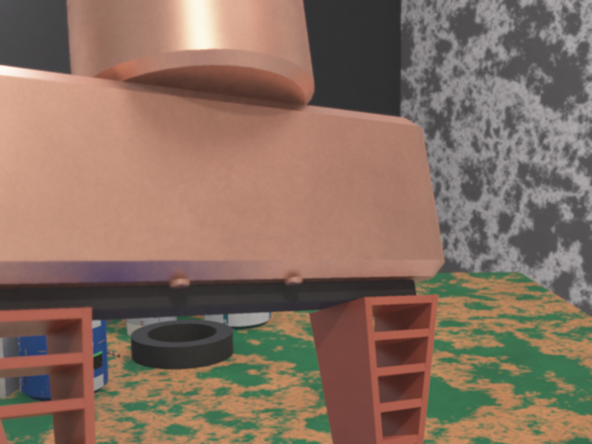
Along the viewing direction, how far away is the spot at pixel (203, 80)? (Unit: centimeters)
20.7 cm
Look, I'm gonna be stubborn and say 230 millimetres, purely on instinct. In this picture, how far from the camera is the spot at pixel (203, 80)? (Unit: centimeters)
20.7 cm
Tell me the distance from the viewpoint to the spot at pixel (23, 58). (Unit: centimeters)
352.3 cm
